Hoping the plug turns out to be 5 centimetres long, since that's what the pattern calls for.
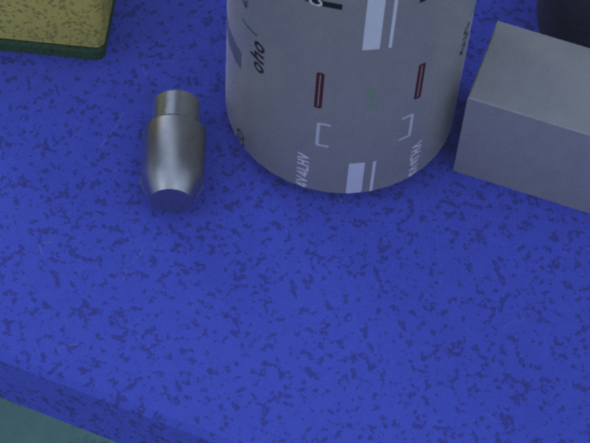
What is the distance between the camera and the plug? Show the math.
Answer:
Real span ≈ 4.1 cm
Edge pixels: (170, 212), (177, 89)
Span in the image = √((177 − 170)² + (212 − 89)²) = 123 px
Focal length ≈ 1870 px
Distance from the camera = focal length × real span / span in the image = 1870 × 4.1 / 123 = 62.3 cm
